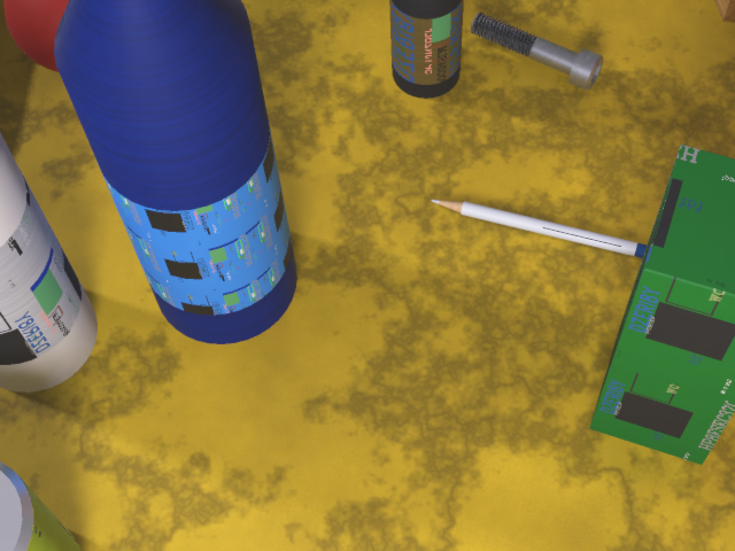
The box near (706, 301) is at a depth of 20.8 in.
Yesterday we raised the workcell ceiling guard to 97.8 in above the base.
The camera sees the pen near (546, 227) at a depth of 29.6 in.
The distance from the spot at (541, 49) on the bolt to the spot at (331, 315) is 9.1 in.
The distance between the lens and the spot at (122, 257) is 30 in.
